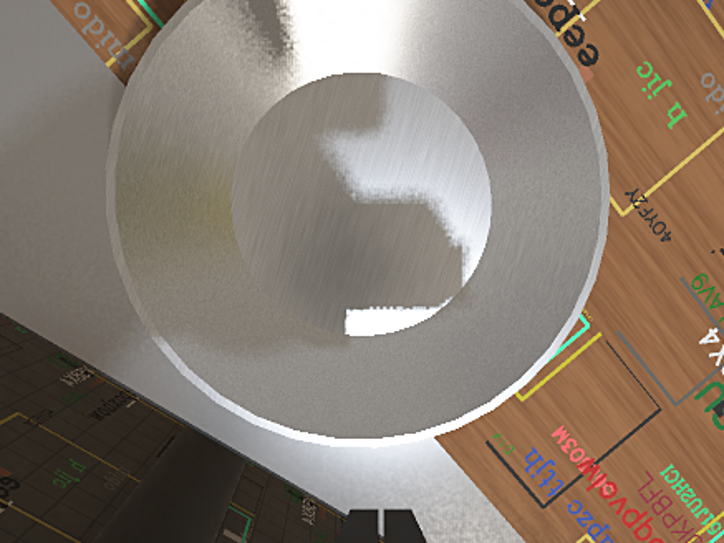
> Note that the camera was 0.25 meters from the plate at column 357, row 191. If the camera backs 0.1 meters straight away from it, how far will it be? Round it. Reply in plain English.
Going by the figure you gave, it's 0.35 meters.
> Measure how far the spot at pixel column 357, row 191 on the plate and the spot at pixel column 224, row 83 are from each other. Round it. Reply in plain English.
I get 0.06 meters.
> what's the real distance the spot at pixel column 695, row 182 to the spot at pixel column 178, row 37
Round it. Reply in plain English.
0.2 meters
